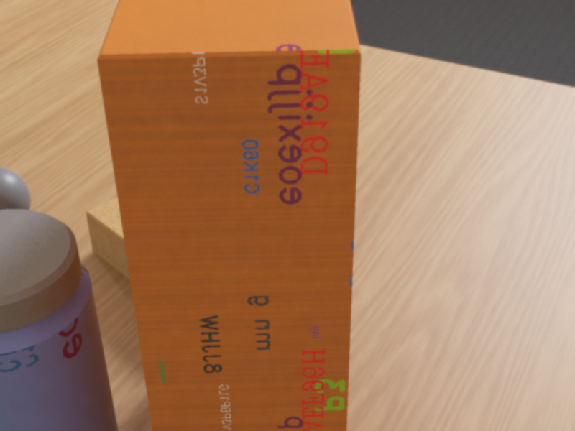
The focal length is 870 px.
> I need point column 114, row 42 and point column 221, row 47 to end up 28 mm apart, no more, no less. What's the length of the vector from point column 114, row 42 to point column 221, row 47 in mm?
23 mm
